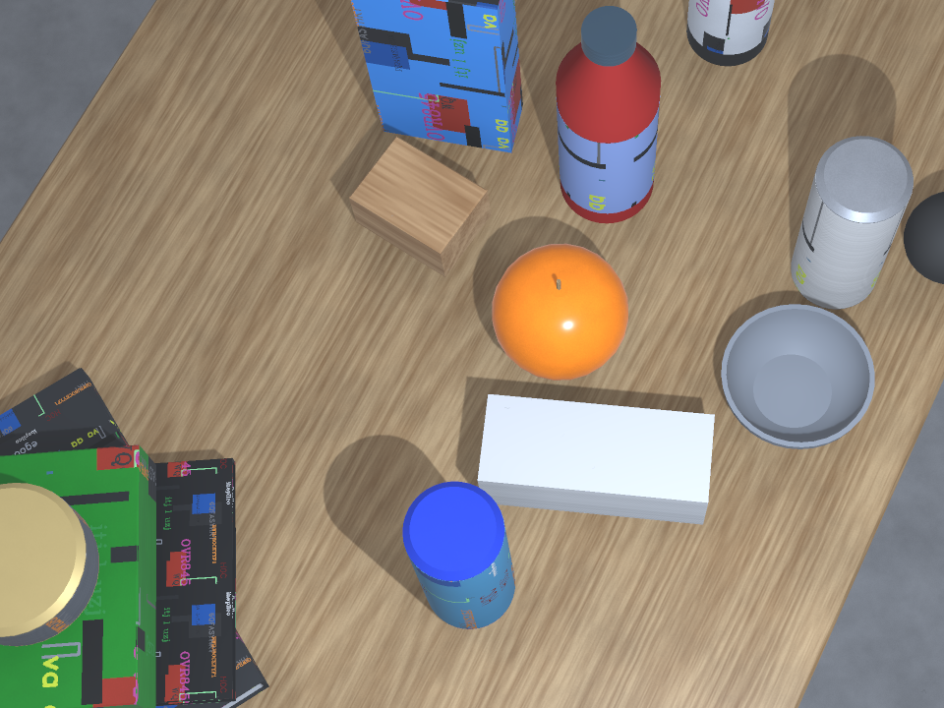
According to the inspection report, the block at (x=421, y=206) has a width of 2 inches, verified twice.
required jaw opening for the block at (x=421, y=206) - 2 inches
